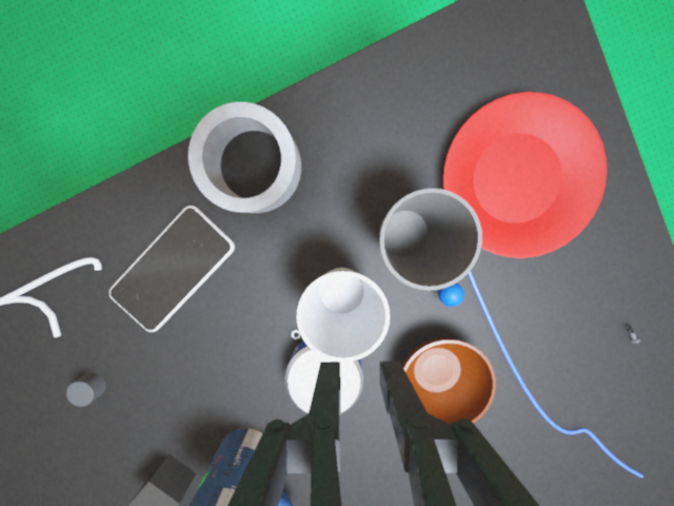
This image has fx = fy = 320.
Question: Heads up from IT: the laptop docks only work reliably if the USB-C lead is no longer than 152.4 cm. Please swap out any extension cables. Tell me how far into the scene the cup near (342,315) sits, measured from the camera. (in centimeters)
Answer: 36 cm.

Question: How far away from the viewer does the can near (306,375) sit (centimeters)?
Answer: 34.2 cm.

